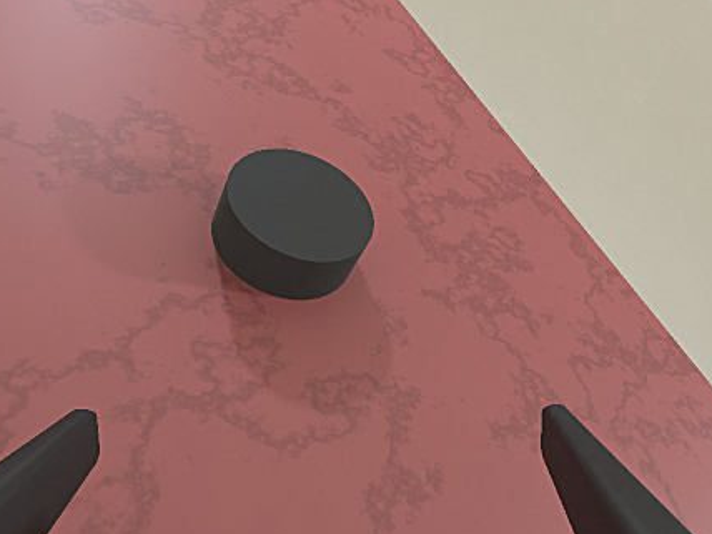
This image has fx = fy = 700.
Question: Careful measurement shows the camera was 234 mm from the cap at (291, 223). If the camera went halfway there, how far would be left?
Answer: 117 mm

